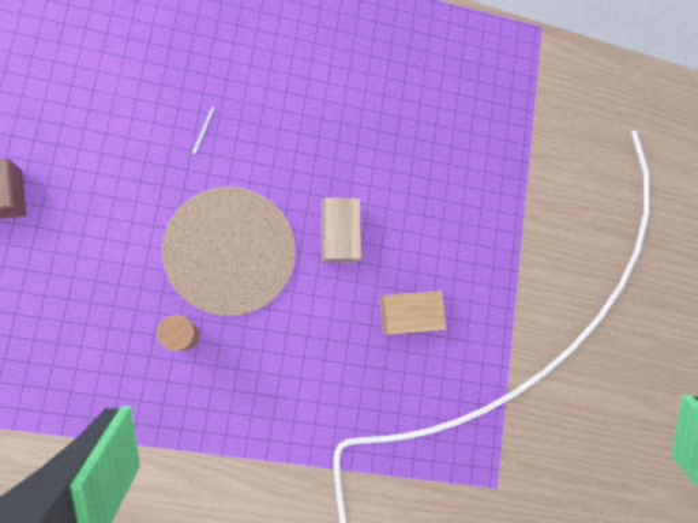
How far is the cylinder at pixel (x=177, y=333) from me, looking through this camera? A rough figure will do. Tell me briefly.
It's about 37 centimetres away.
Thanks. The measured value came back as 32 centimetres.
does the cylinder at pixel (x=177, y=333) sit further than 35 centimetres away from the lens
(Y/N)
N
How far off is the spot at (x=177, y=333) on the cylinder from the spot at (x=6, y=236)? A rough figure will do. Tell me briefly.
I get 14 centimetres.
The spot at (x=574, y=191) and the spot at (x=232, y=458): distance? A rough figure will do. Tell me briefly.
It comes to 30 centimetres.
